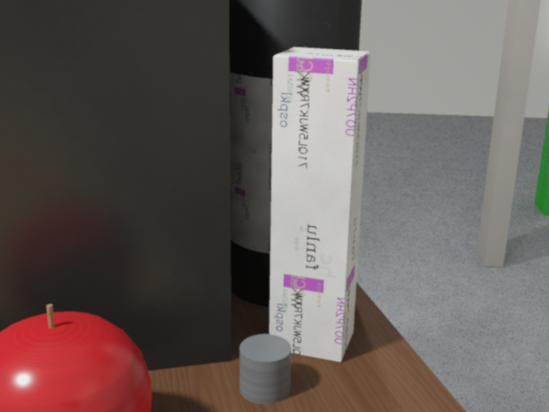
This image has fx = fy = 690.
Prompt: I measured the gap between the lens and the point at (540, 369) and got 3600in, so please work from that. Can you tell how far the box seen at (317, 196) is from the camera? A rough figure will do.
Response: 15in

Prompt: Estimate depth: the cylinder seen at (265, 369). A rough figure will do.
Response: 14in

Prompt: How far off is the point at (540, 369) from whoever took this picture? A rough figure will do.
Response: About 75in, going by the photo. Is 3600in a typo?

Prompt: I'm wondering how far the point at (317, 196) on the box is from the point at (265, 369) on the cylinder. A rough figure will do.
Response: 4in

